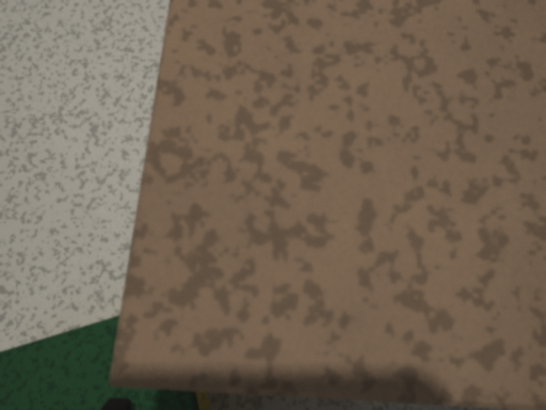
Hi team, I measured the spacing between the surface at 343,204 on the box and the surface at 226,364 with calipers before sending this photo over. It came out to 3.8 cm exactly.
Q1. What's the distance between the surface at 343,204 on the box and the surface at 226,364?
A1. 3.8 cm

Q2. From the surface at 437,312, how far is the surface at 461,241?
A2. 1.5 cm

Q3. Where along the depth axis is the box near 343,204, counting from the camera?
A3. 8.7 cm

